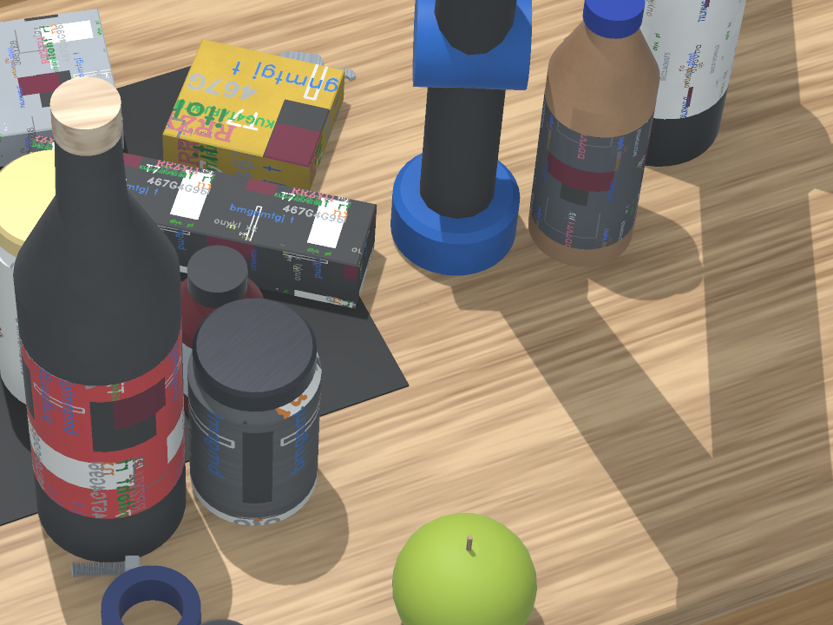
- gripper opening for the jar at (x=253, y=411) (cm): 6
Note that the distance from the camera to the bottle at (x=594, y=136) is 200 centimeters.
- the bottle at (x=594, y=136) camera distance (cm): 200
